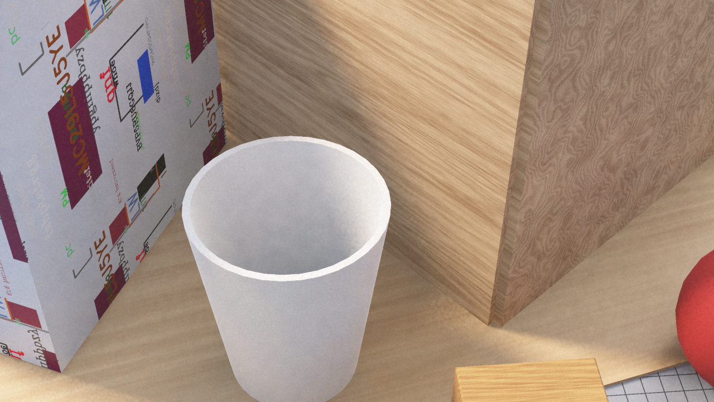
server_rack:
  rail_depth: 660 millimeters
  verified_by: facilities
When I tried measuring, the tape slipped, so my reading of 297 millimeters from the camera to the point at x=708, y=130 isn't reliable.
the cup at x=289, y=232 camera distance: 466 millimeters.
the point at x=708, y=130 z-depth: 553 millimeters.
